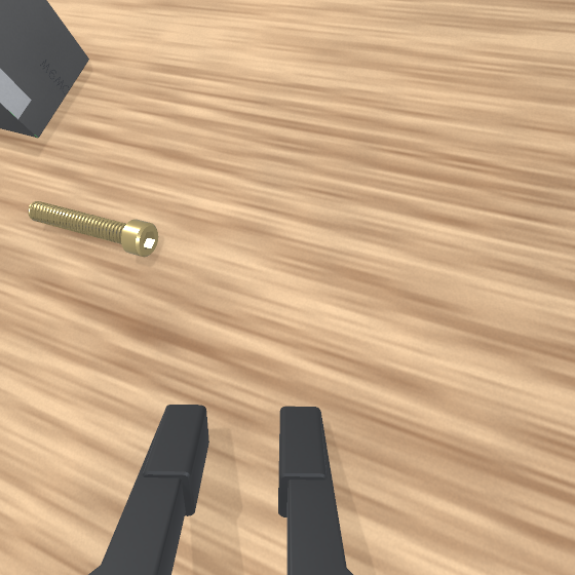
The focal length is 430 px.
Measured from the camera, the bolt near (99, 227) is 15.4cm away.
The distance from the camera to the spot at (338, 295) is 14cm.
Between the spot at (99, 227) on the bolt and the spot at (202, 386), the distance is 6.9cm.
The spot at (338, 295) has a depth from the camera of 14cm.
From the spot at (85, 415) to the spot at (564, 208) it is 16.8cm.
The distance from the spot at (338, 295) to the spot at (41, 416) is 10.7cm.
